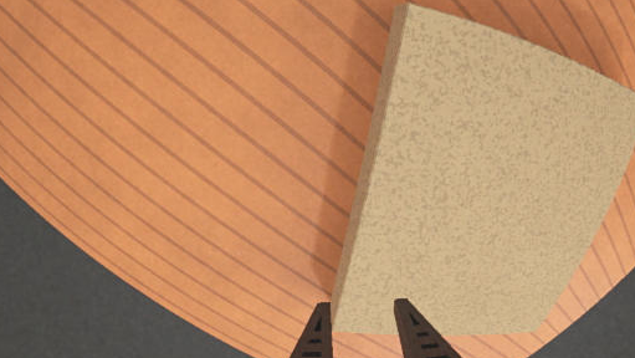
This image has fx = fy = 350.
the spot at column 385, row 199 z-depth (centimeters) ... 17.2
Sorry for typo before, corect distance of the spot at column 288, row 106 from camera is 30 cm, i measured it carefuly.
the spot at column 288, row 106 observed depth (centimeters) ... 30
